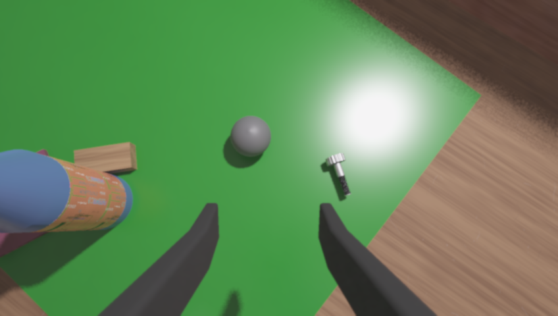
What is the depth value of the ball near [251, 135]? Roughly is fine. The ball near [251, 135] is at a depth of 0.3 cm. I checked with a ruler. I think there's been a mix-up: it looks like 0.3 m, not 0.3 cm.
